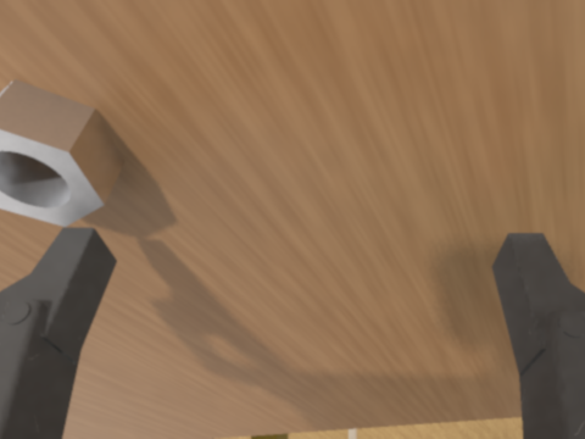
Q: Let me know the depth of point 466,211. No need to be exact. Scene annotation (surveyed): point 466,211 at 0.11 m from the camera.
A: The answer is 0.11 m.
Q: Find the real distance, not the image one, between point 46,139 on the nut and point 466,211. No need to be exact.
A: It comes to 0.09 m.
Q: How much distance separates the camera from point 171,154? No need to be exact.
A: 0.1 m.
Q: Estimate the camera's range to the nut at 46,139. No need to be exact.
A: The camera is 0.09 m from the nut at 46,139.
